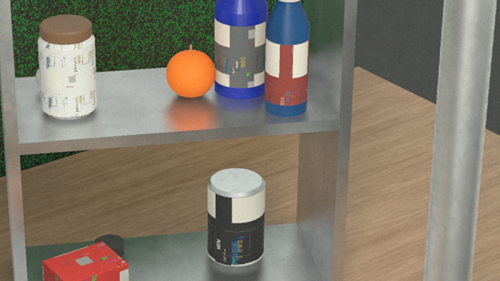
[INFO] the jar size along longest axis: 0.4ft
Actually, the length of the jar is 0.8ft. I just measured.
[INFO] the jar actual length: 0.8ft
